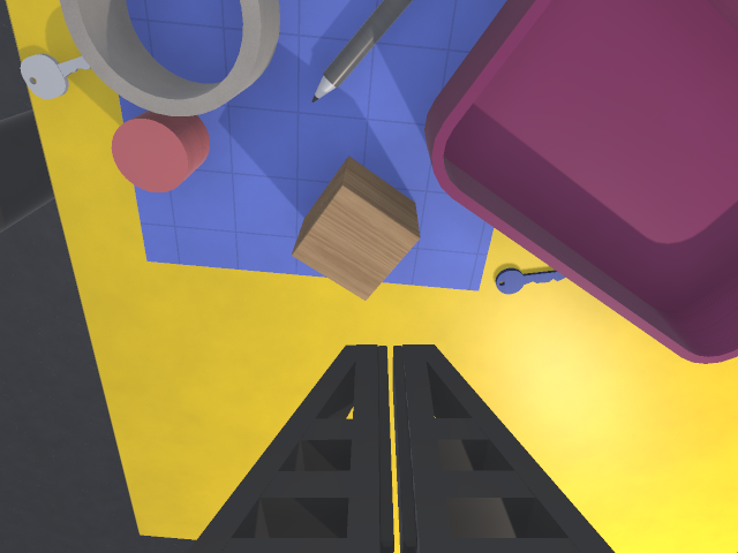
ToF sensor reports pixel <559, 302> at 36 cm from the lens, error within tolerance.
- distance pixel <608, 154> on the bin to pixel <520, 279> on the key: 9.9 cm
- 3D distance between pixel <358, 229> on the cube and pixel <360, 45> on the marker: 10 cm
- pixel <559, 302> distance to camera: 36 cm
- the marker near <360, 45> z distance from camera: 26.4 cm
